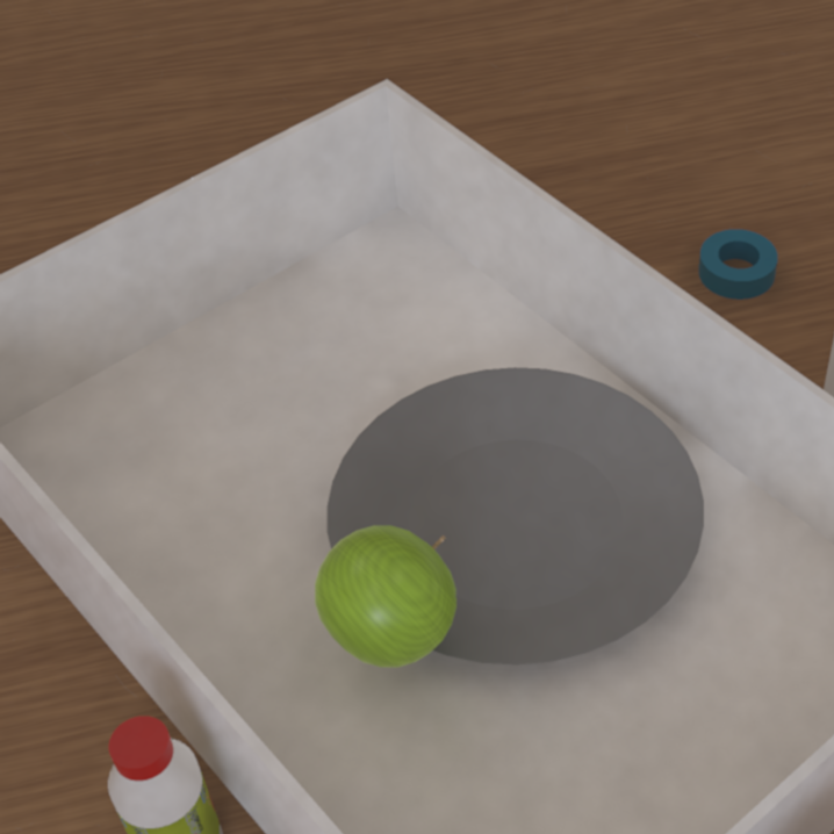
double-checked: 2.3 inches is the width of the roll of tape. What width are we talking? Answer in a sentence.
Edge to edge, the roll of tape spans 2.3 inches.
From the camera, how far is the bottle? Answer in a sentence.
The distance from the camera to the bottle is 29.9 inches.
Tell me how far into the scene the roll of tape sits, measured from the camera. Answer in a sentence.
The roll of tape sits 44.5 inches from the camera.
